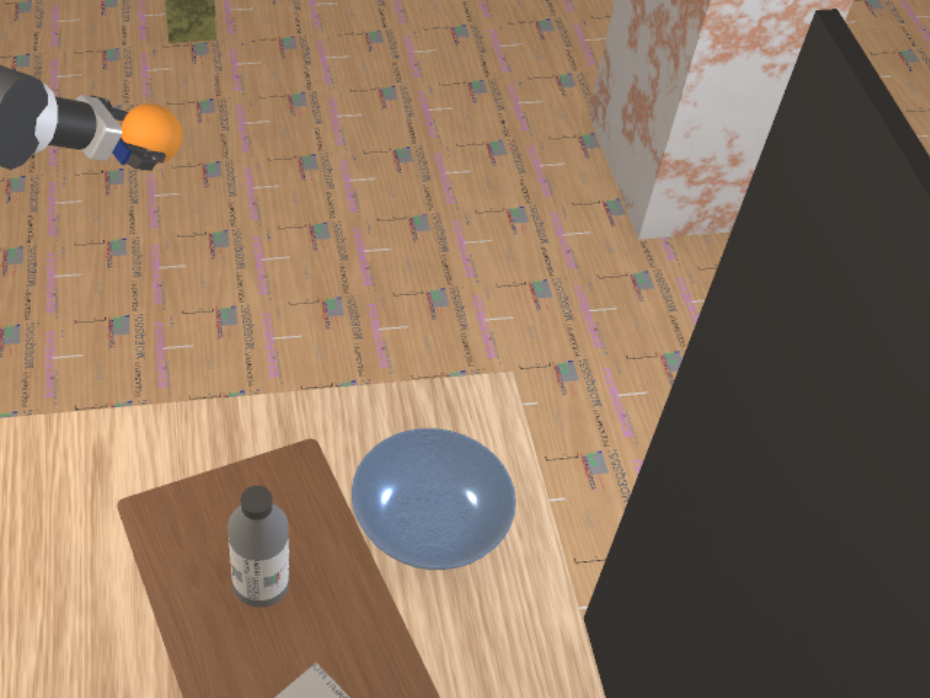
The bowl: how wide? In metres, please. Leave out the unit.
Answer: 0.171
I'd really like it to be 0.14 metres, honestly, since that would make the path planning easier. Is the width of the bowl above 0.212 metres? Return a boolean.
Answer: false
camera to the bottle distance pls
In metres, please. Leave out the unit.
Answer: 1.189
